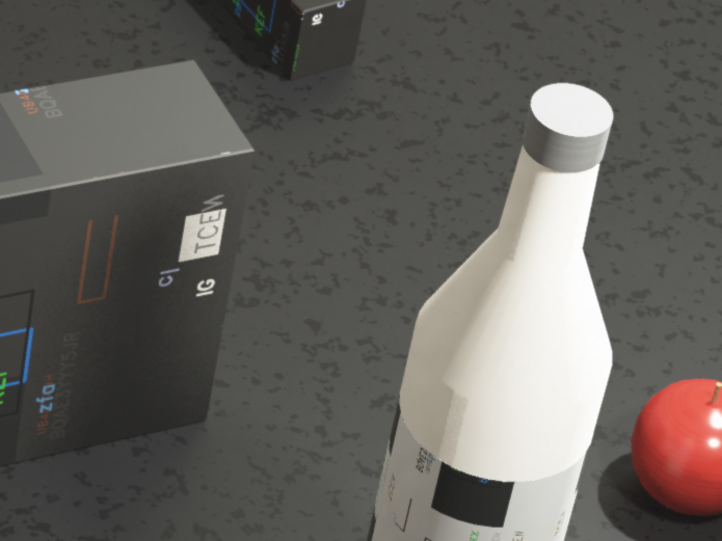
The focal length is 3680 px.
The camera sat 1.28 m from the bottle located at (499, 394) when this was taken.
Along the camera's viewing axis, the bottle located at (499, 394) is 1.28 m out.
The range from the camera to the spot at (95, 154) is 1.4 m.
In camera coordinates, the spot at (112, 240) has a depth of 1.41 m.
